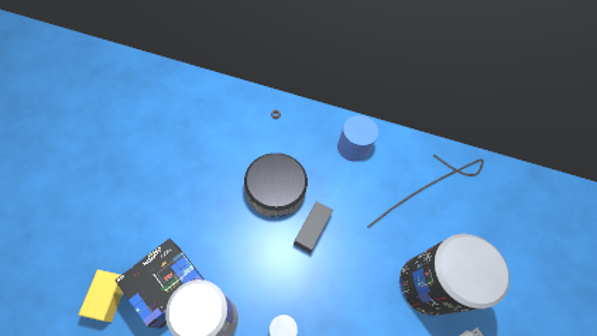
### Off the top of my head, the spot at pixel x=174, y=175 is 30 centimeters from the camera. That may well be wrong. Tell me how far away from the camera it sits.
Around 48 centimeters.

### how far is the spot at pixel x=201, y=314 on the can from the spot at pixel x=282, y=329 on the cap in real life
Just about 13 centimeters.

